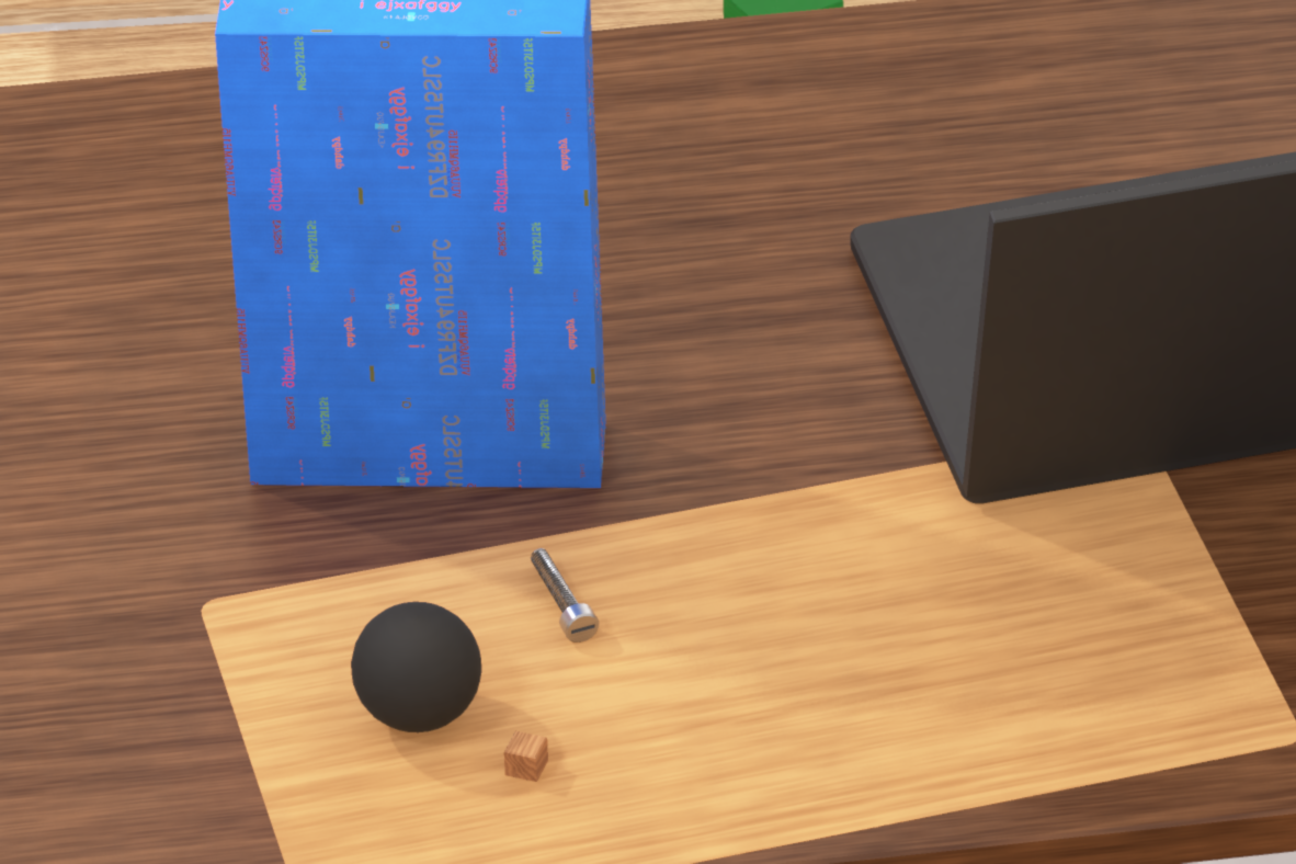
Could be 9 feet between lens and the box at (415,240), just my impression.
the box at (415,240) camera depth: 12 feet.
